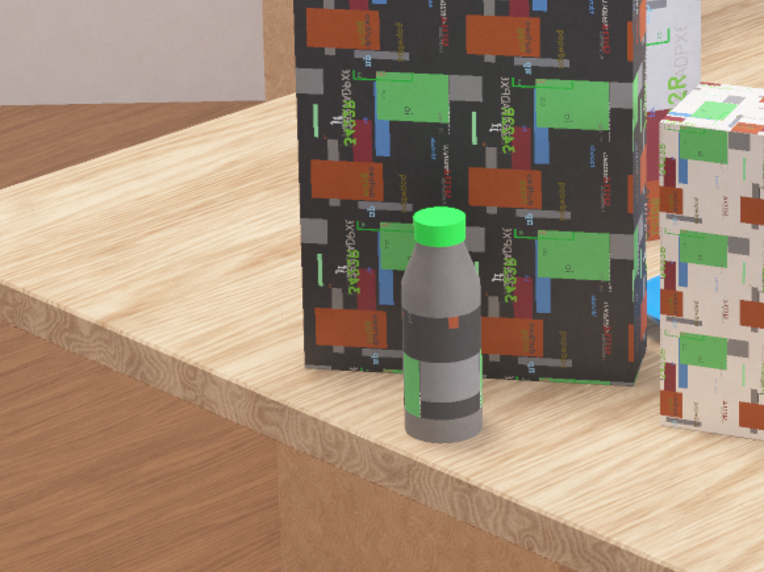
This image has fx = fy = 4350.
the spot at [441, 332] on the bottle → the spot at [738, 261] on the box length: 0.18 m.
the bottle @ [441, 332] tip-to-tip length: 0.14 m.
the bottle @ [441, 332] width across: 0.05 m.
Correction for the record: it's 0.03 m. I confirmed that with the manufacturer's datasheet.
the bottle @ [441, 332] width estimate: 0.03 m.
